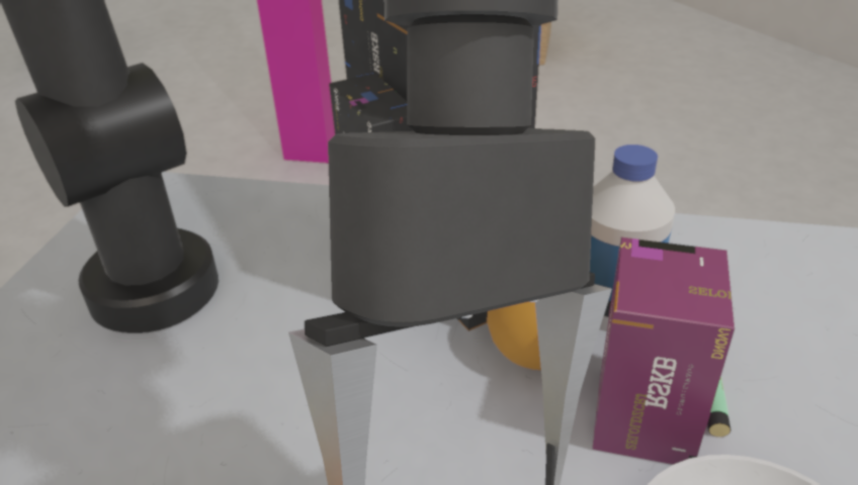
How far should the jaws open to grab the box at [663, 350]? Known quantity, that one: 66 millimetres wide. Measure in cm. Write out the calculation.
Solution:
Real size = 6.6 cm (as stated)
Answer: 6.6 cm
